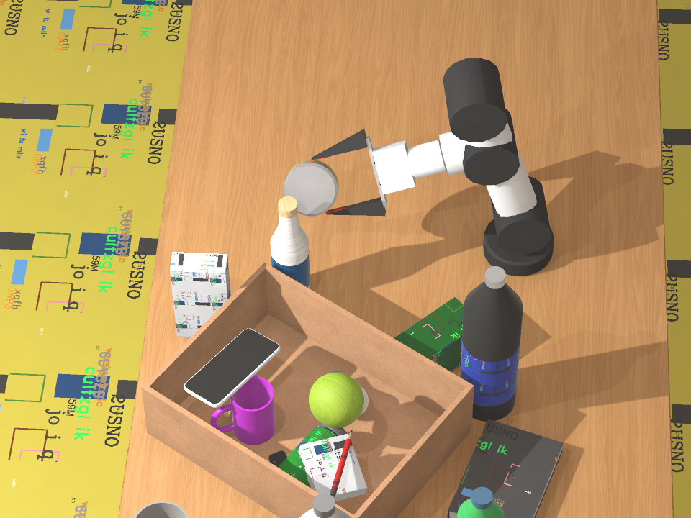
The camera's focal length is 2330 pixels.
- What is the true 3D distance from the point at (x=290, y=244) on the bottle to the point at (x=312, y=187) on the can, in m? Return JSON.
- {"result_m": 0.1}
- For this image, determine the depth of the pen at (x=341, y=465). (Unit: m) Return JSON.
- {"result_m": 3.44}
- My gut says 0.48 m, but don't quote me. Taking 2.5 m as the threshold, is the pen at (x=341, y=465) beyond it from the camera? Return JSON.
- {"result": true}
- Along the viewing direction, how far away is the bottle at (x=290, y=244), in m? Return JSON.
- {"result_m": 3.62}
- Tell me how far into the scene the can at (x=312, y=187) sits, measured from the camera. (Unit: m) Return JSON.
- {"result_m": 3.63}
